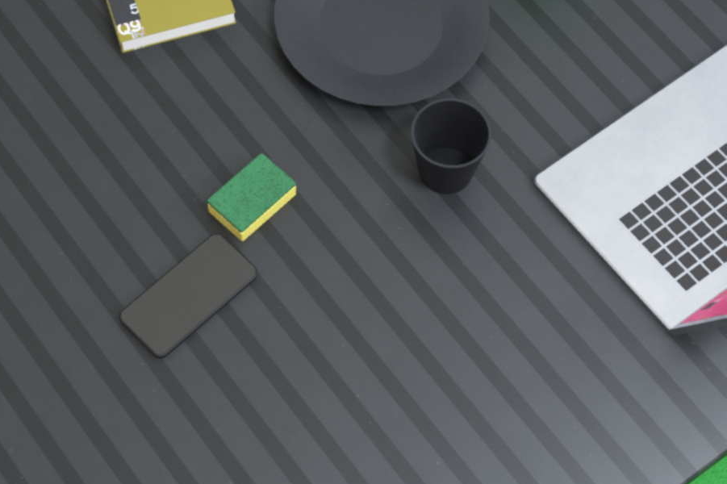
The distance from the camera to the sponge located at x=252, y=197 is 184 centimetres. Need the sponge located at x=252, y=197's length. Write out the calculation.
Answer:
Depth: about 184.0 cm, as given
Edge pixels: (222, 222), (281, 170)
Apparent span = sqrt((281 - 222)^2 + (222 - 170)^2) = 79 px
Focal length: about 1640 px
Actual span = depth * apparent span / focal length = 184.0 * 79 / 1640 = 8.9 cm
